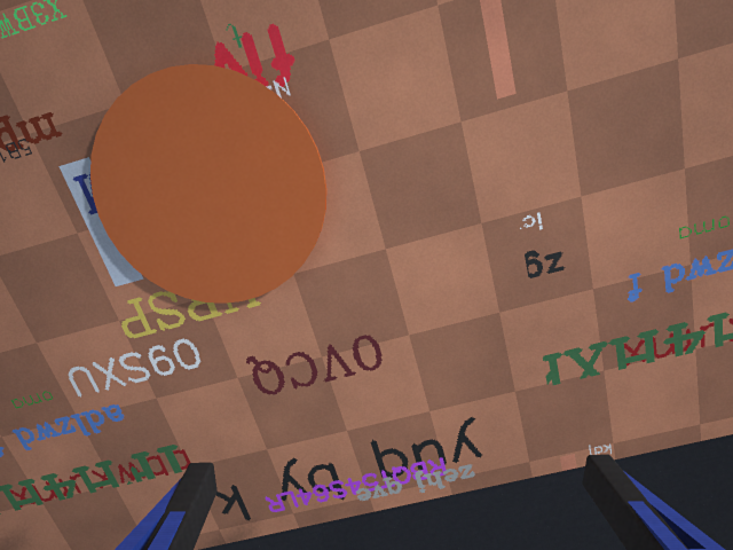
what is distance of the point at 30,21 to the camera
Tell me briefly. Close to 14.3 centimetres.
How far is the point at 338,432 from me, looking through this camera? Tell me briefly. 18.9 centimetres.
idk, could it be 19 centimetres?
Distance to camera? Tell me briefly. 18.9 centimetres.
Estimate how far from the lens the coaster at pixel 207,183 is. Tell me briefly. 15.4 centimetres, roughly.
